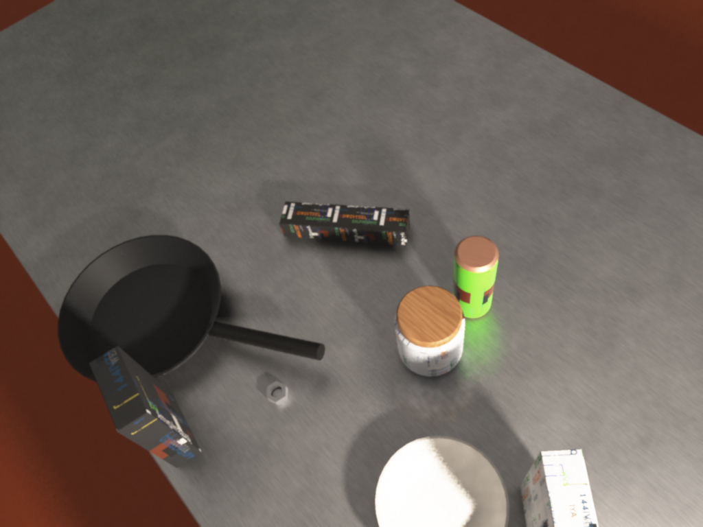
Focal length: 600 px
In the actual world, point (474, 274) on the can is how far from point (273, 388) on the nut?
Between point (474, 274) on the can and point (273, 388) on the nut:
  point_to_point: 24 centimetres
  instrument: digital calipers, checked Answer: 24 centimetres
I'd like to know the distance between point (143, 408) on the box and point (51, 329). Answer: 104.5 centimetres
